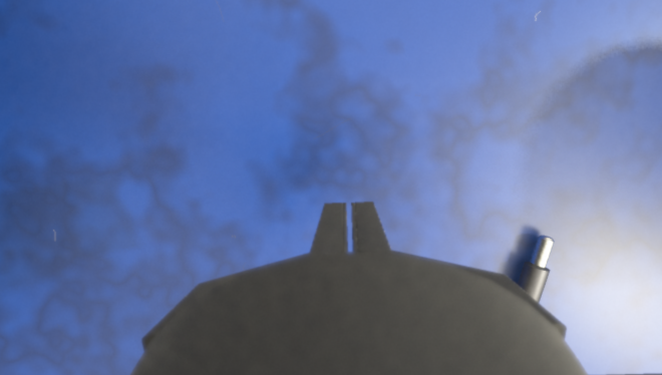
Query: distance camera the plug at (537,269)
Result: 16.4 centimetres
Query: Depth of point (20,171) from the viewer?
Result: 15.7 centimetres
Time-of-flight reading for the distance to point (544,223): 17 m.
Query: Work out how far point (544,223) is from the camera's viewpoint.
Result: About 17 centimetres, going by the photo. Is 17 m a typo?
